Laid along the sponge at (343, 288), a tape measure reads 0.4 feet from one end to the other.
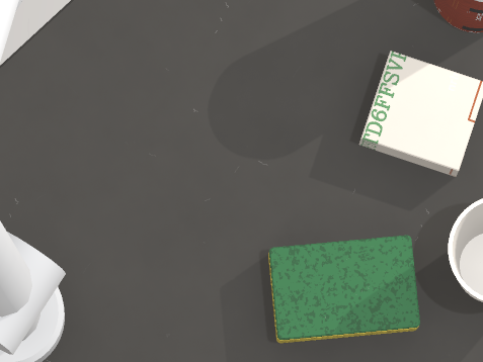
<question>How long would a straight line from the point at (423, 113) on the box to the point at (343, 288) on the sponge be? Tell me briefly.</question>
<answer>I get 0.5 feet.</answer>
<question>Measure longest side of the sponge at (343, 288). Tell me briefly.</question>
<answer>It's 0.4 feet long.</answer>
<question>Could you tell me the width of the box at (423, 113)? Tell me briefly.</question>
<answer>0.3 feet</answer>
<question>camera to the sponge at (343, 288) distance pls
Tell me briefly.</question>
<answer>11.1 feet from the camera.</answer>
